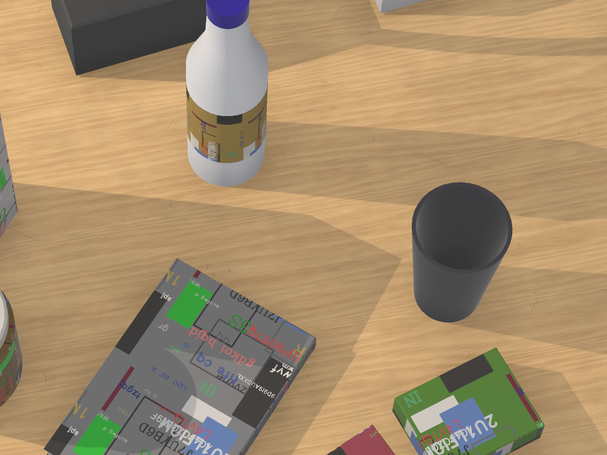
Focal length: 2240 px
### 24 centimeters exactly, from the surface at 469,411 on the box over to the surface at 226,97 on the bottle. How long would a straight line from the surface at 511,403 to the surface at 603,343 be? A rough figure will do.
8 centimeters.

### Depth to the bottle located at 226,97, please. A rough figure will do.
134 centimeters.

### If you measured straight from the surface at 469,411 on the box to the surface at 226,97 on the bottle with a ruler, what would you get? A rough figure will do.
24 centimeters.

